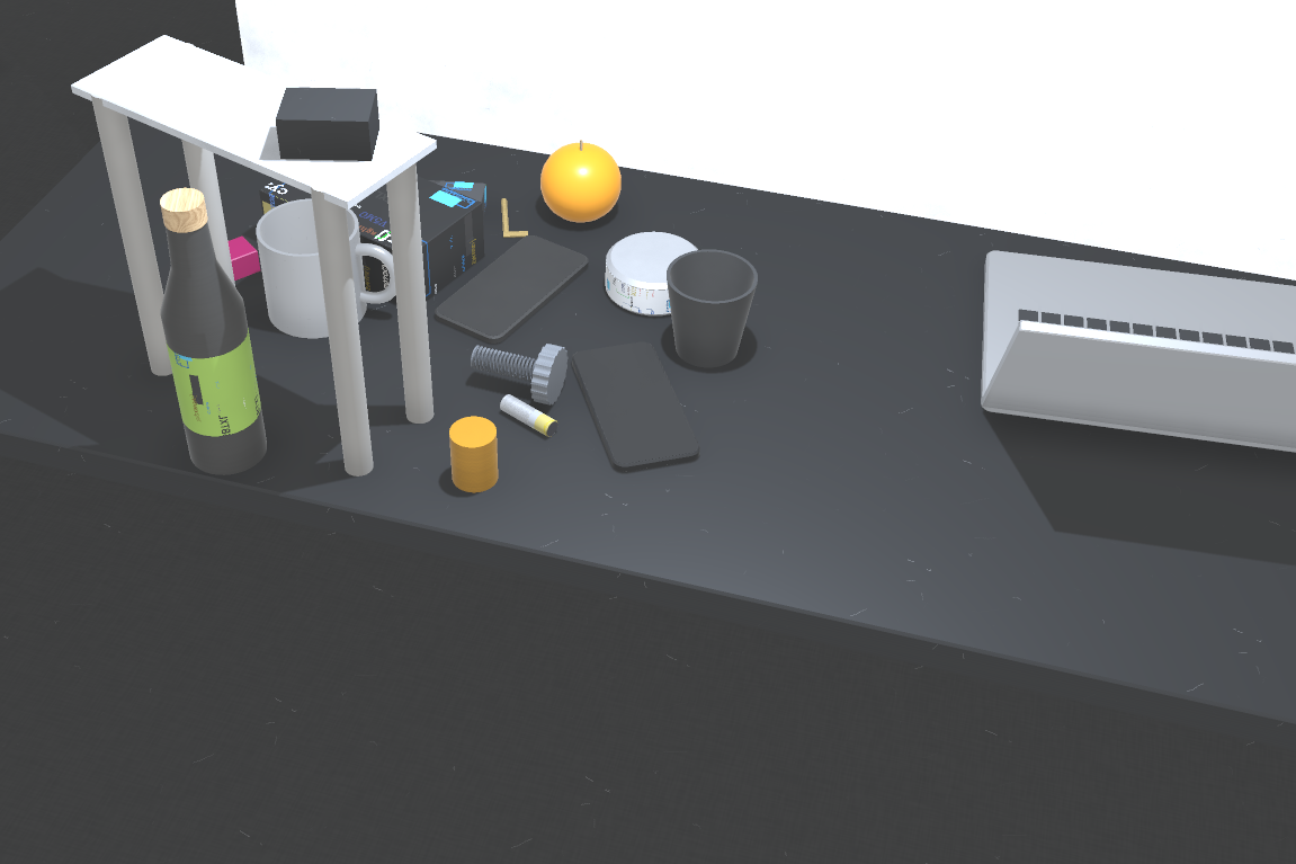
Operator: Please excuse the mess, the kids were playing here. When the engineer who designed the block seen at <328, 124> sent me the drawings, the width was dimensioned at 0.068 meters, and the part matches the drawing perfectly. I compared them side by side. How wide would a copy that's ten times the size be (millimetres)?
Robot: 680 millimeters
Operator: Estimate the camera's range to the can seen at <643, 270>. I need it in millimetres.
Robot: 1382 millimeters
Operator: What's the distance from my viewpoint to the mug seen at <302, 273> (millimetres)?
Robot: 1321 millimeters
